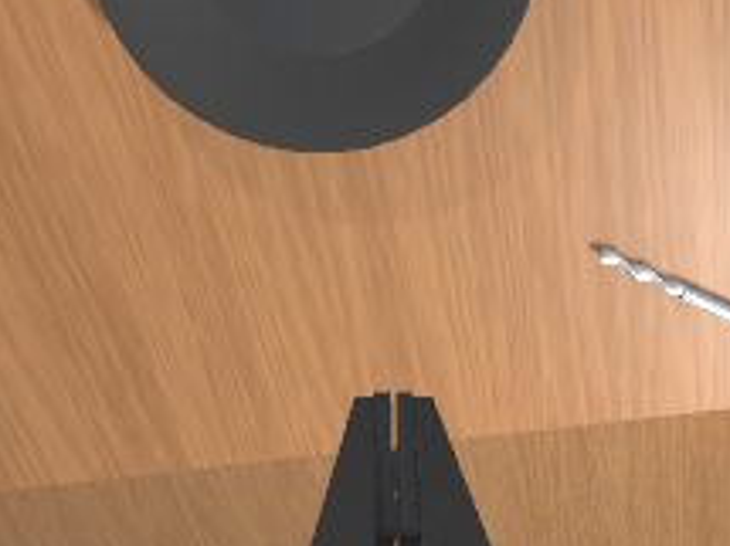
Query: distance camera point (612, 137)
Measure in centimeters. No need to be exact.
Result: Its depth is about 45 centimeters.
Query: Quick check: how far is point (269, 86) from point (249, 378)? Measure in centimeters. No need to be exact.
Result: My estimate is 21 centimeters.
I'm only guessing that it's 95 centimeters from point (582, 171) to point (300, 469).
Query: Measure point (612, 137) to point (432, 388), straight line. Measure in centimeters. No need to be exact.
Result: The distance is about 20 centimeters.
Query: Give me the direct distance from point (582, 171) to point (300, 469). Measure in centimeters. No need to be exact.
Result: I'd say 151 centimeters.
